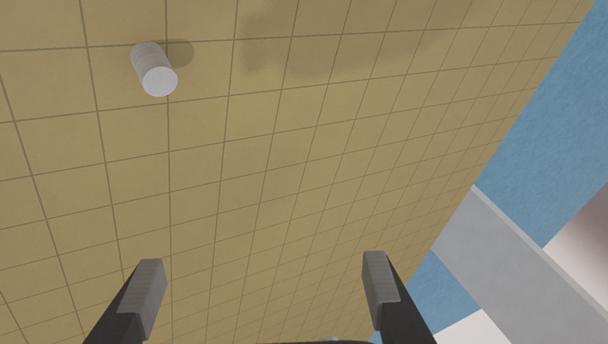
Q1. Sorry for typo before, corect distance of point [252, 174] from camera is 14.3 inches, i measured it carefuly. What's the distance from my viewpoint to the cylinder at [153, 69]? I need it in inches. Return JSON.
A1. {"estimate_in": 8.7}

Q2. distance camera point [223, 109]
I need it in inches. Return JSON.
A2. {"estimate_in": 11.8}

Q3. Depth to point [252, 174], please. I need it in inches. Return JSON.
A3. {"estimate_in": 14.3}

